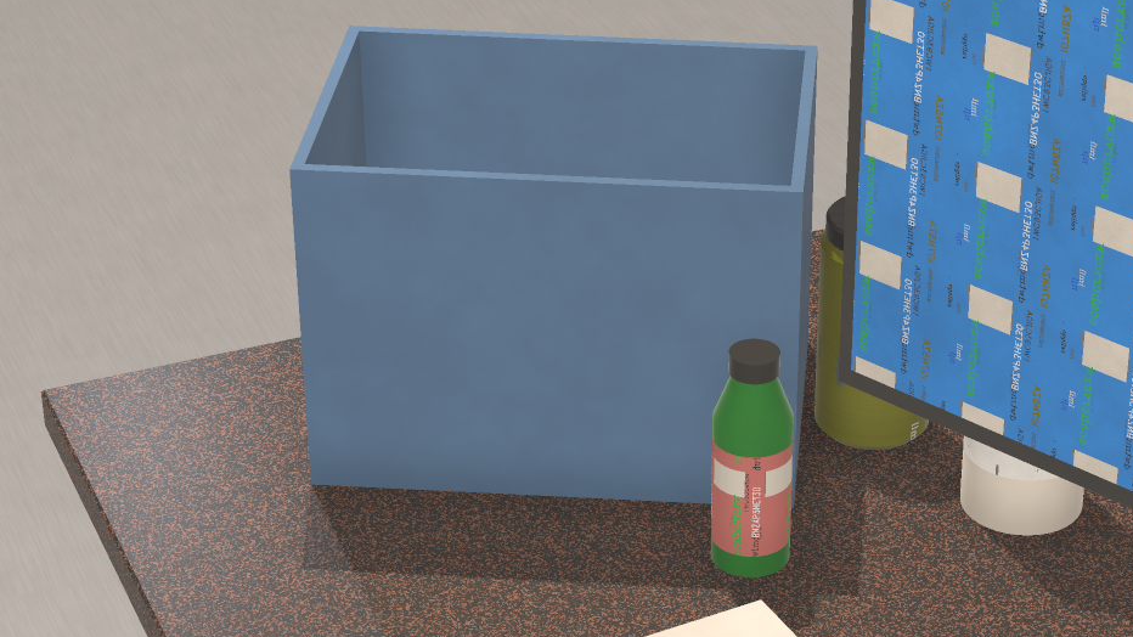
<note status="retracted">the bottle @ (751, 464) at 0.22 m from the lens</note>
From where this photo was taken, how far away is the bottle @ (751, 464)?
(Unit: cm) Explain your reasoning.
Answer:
True size ~ 4.6 cm
Opposite edges: (713, 457), (792, 459)
Apparent size = sqrt((792 - 713)**2 + (459 - 457)**2) = 79 px
Focal length ~ 3020 px
Depth = focal length * true size / apparent size = 3020 * 4.6 / 79 = 175.8 cm
